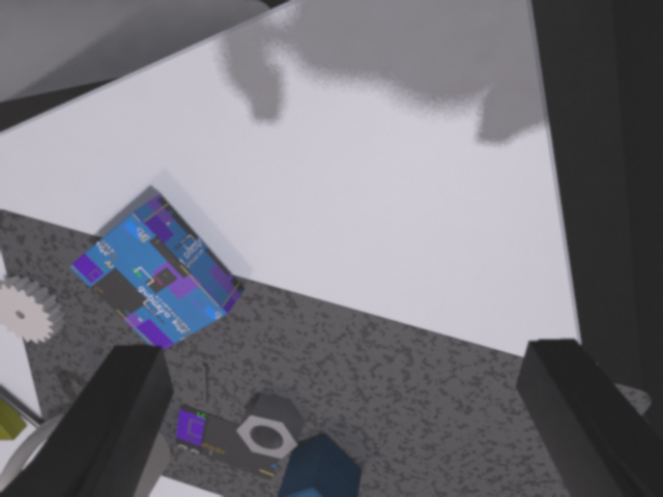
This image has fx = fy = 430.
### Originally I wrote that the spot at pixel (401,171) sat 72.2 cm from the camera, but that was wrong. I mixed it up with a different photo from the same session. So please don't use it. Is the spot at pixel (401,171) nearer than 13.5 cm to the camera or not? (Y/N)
N.

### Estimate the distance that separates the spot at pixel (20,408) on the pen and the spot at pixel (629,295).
120.3 cm.

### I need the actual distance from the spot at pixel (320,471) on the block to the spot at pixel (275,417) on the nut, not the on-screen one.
4.8 cm.

